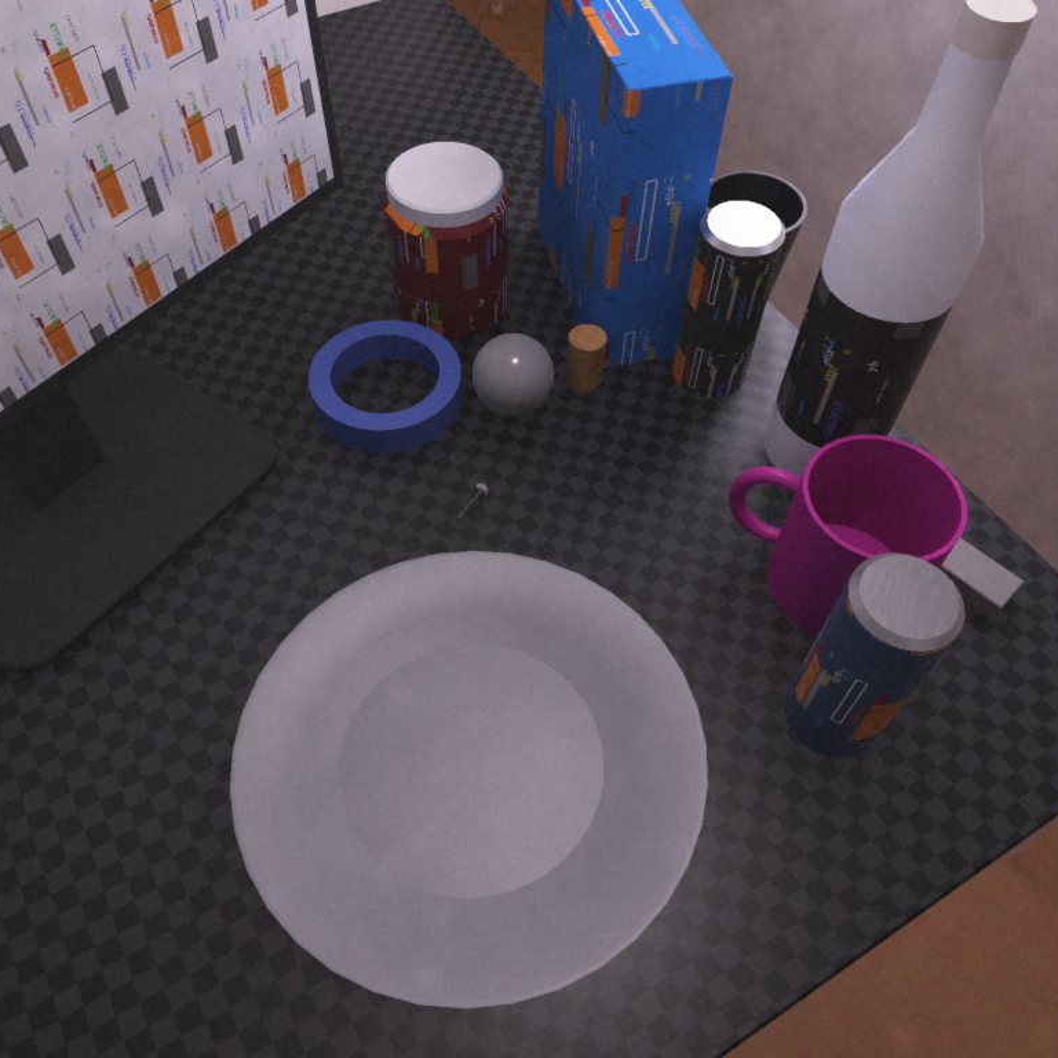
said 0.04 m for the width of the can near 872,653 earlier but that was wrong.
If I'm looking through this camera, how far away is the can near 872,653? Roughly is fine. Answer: The depth is 0.44 m.
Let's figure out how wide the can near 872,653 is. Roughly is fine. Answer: It measures about 0.05 m.
